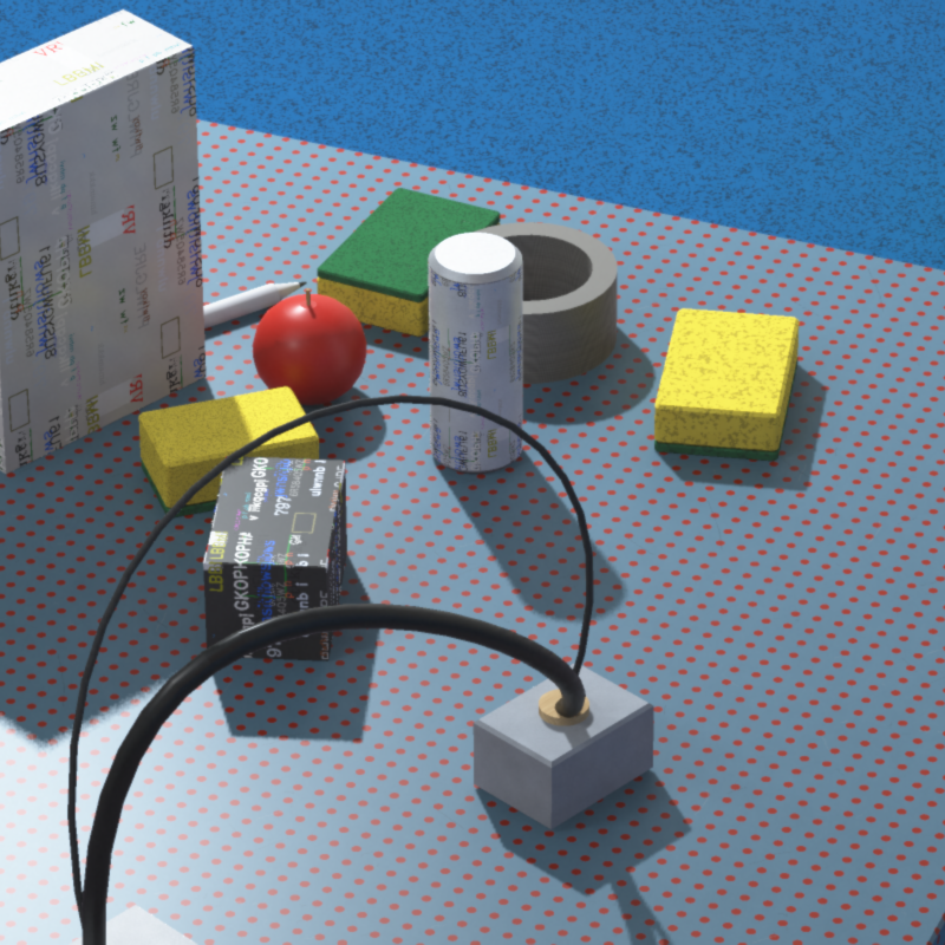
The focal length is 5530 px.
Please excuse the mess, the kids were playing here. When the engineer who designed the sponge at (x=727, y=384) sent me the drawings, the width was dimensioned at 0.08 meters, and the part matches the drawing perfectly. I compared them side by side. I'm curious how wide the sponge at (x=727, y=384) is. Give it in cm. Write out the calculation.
Physical span: about 8.0 cm, as given
So the width is 8.0 cm.
